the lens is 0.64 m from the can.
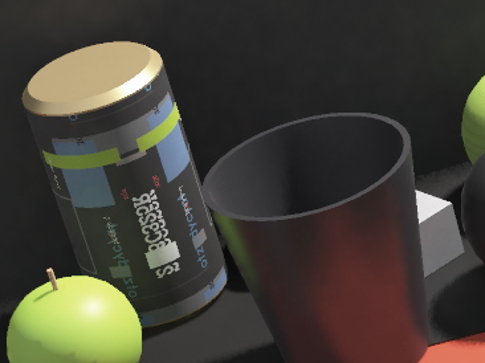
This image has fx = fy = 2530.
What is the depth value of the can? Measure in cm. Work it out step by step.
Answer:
Distance ≈ 64.0 cm (your figure)
Answer: 64.0 cm
